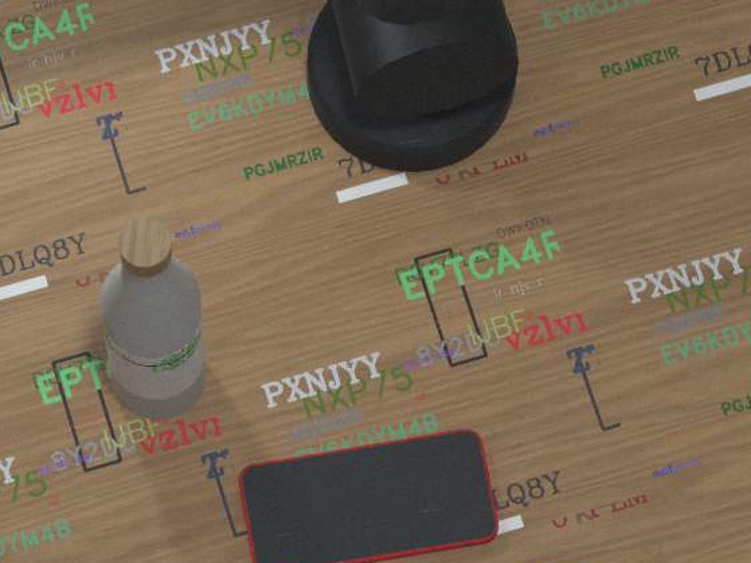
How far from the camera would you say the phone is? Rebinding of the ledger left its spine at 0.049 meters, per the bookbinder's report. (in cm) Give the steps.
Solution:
Real size ≈ 7.4 cm
Opposite edges: (359, 446), (378, 560)
Apparent size = √((378 − 359)² + (560 − 446)²) = 116 px
Focal length ≈ 3810 px
Distance from the camera = focal length × real size ÷ apparent size = 3810 × 7.4 ÷ 116 = 243.1 cm
